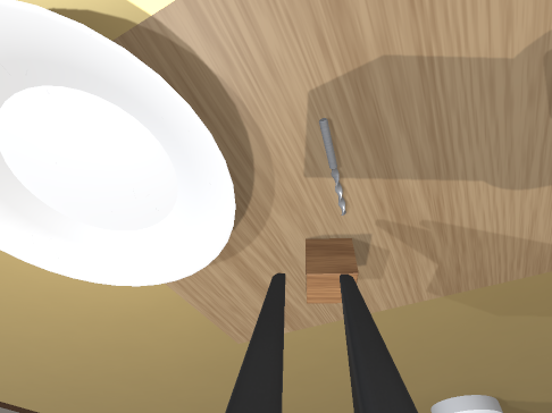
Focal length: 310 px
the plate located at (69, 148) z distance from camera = 6.6 inches
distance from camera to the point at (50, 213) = 7.7 inches
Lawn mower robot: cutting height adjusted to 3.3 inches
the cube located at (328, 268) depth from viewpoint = 7.2 inches
